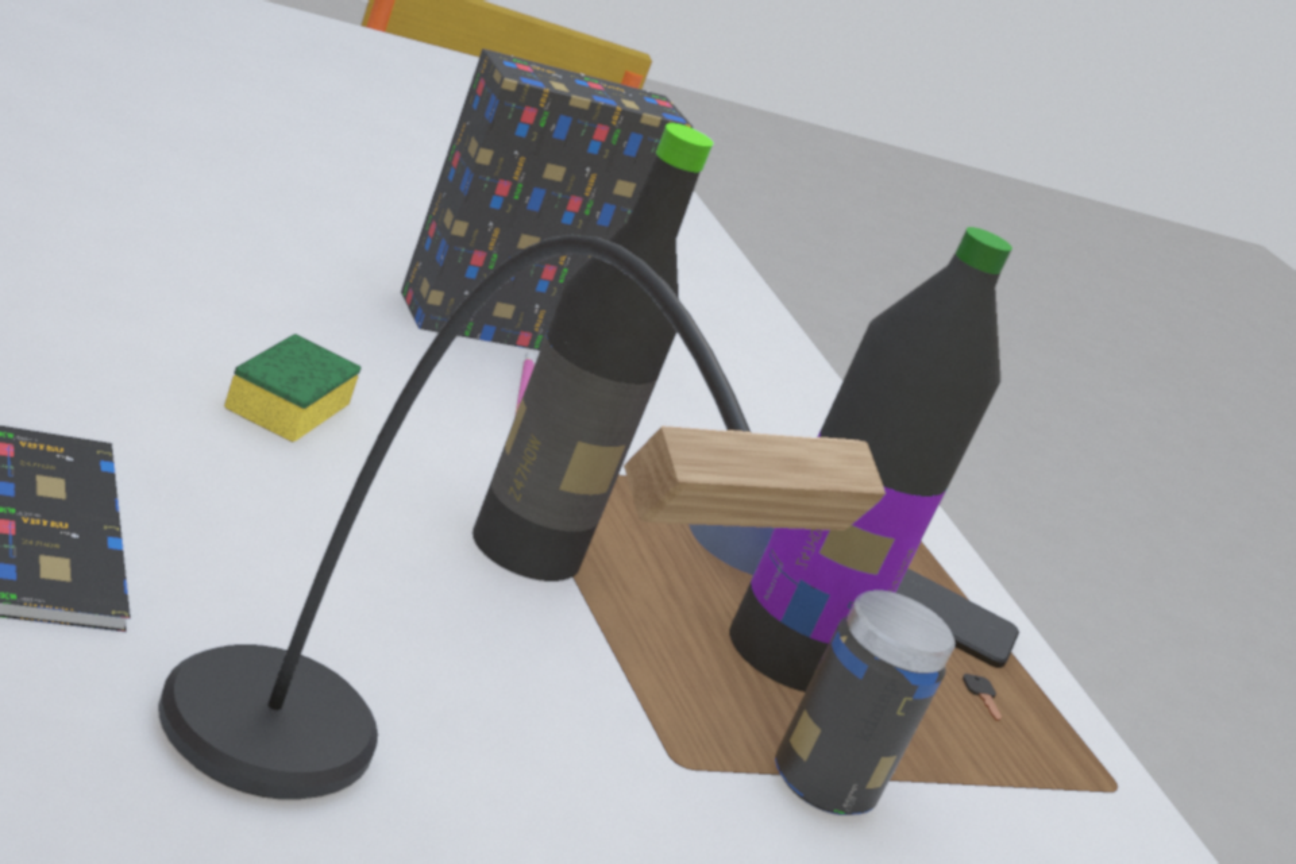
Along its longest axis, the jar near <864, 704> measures 13.3 centimeters.
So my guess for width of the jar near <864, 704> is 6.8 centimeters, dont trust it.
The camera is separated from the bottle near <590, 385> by 112.9 centimeters.
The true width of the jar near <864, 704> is 6.5 centimeters.
